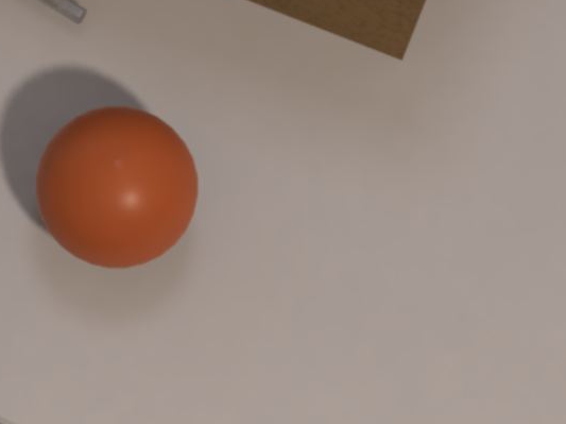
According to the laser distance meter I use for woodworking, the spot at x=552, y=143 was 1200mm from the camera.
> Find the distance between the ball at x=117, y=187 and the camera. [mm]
1113
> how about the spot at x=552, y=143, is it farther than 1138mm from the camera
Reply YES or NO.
YES.
